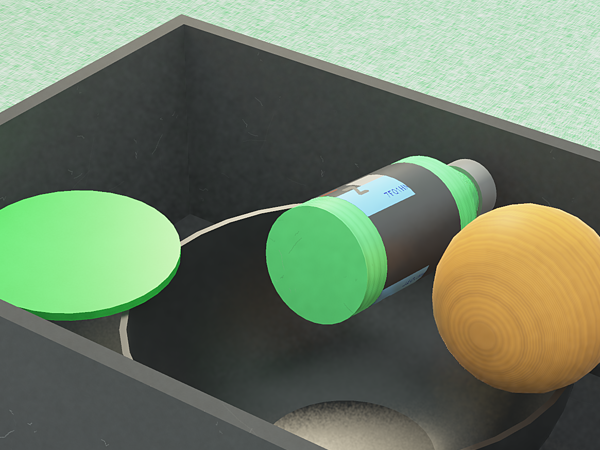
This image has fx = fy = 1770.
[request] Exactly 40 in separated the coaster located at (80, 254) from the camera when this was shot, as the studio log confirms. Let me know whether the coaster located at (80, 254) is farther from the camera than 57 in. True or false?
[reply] False.
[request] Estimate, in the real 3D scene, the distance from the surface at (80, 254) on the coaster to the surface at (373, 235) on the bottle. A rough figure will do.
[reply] 7 in
